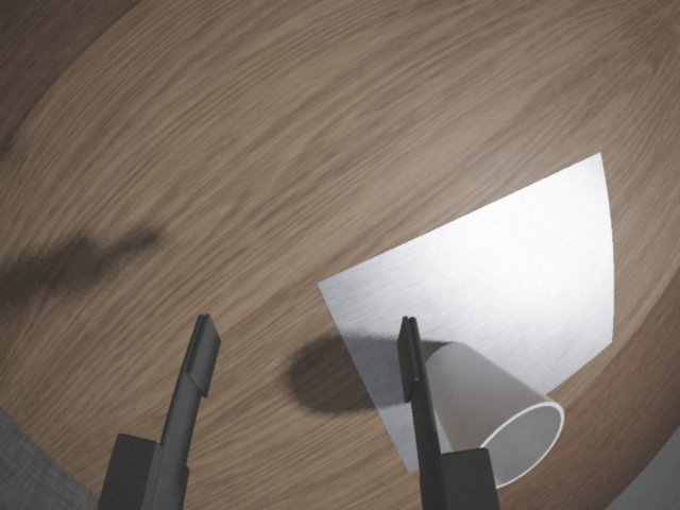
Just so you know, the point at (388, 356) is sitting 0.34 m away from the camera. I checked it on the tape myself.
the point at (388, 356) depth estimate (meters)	0.34
